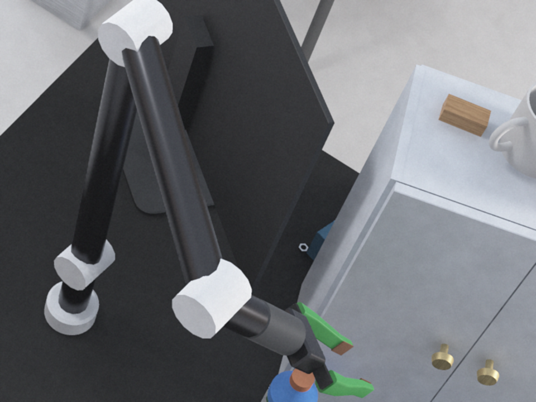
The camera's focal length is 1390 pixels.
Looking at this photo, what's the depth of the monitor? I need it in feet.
6 feet.
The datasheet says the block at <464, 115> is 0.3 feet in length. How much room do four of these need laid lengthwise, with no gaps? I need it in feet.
1.2 feet.
